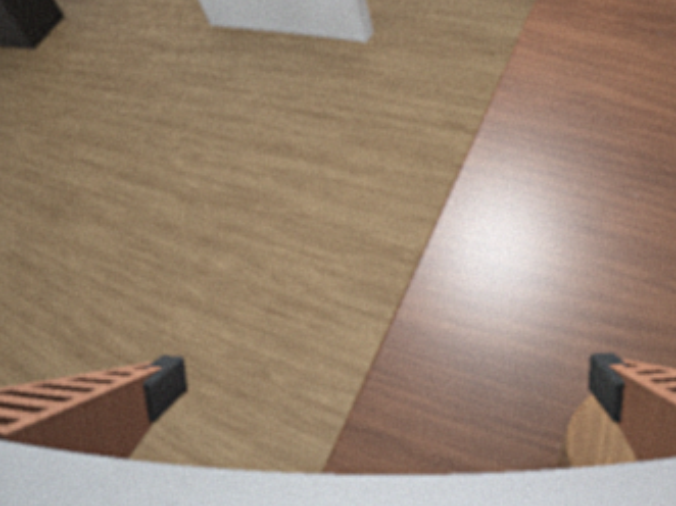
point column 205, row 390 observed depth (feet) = 4.3
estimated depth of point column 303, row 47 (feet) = 6.1
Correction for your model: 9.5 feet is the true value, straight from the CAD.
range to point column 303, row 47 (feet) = 9.5
